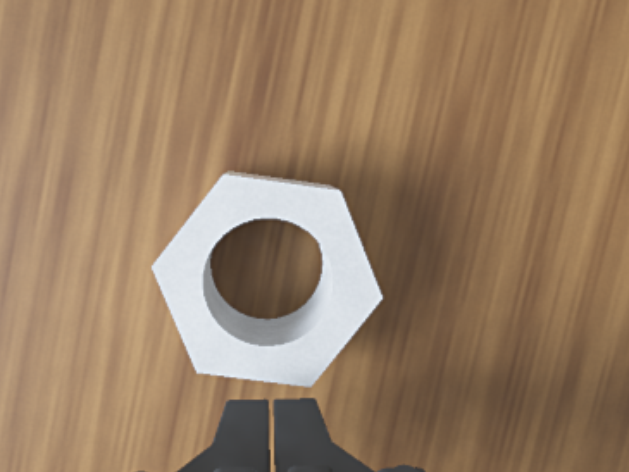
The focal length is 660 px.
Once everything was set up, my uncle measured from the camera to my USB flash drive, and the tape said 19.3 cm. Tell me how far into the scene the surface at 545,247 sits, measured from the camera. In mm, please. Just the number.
150
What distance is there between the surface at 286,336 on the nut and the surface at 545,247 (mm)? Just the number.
63
